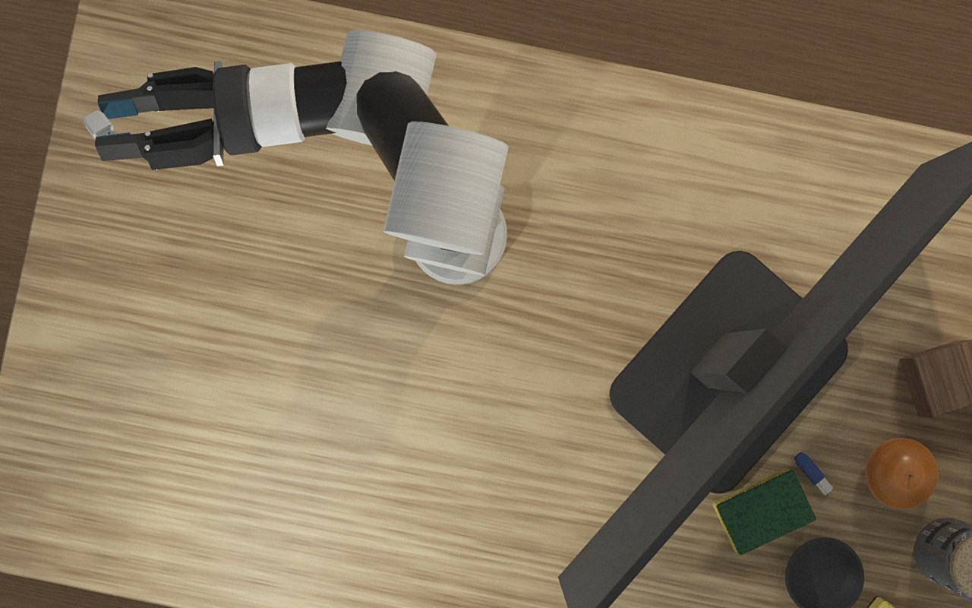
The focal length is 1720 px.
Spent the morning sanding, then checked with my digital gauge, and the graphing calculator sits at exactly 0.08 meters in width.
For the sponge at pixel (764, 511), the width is 0.06 meters.
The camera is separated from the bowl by 1.81 meters.
